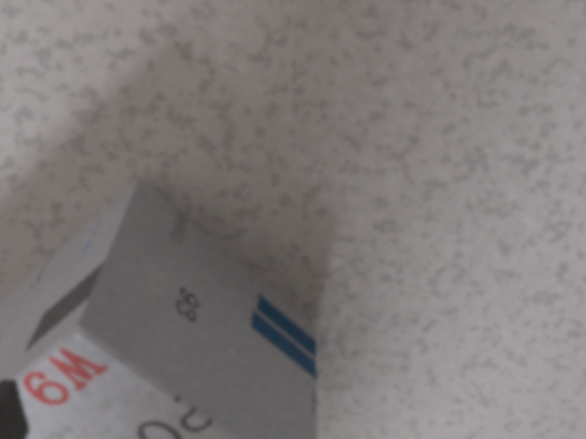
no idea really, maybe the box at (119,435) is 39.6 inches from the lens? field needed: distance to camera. Estimated at 5.7 inches.
